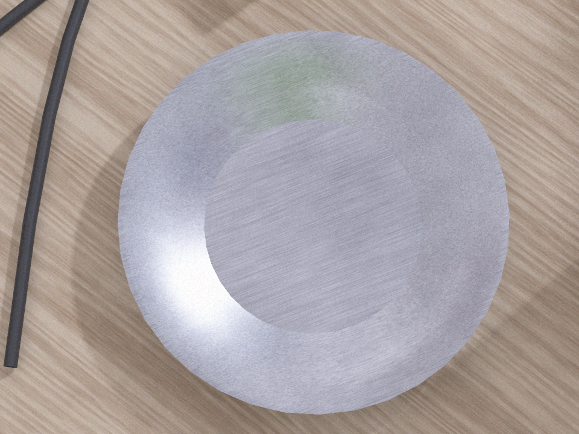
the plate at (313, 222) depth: 83 cm
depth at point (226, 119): 83 cm
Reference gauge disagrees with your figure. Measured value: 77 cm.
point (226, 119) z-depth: 77 cm
